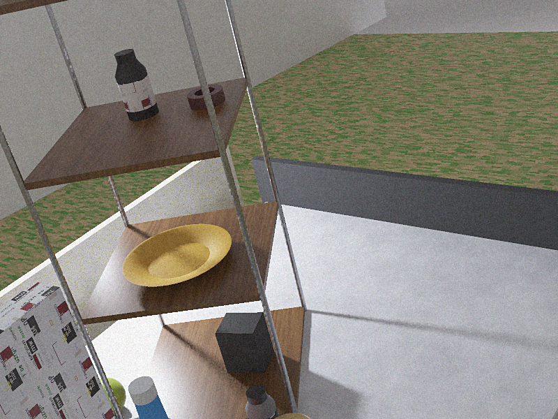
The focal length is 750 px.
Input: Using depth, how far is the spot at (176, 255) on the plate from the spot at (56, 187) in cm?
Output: 336.1 cm
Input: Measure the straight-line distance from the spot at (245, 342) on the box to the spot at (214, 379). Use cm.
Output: 9.9 cm
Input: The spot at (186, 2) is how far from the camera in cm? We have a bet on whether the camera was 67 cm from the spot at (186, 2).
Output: 473.1 cm
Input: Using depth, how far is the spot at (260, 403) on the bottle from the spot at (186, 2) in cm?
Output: 399.7 cm
